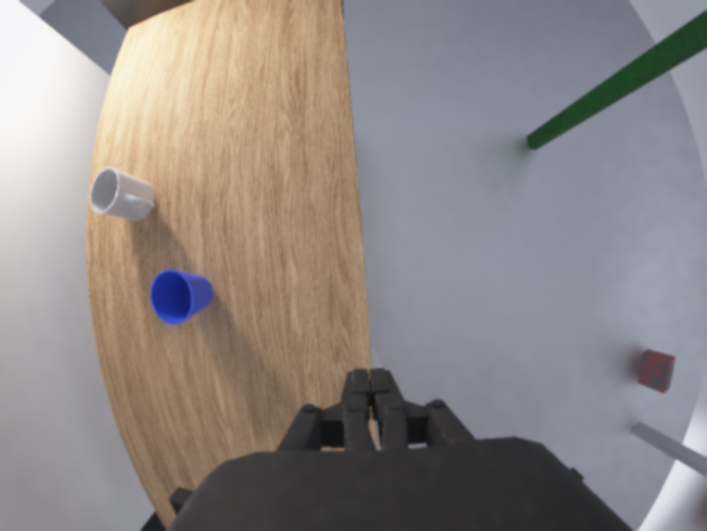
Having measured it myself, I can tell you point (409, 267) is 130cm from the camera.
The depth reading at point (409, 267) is 130cm.
